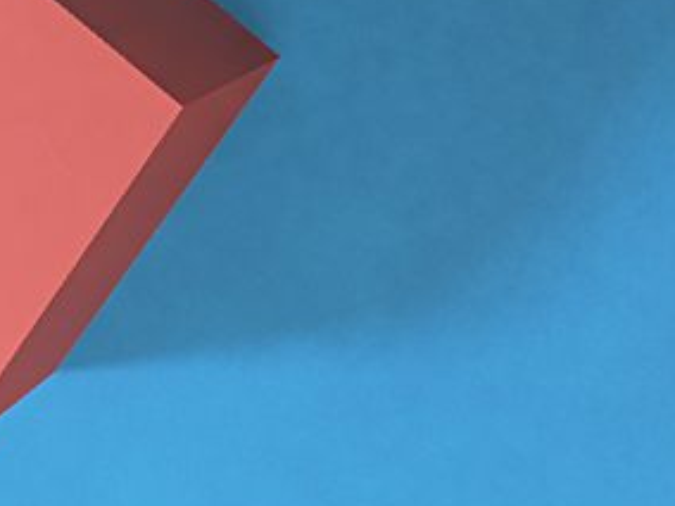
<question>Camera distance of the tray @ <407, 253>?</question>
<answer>I'd estimate 191 millimetres.</answer>
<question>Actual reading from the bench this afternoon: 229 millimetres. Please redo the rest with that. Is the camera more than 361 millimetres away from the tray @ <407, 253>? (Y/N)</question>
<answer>N</answer>
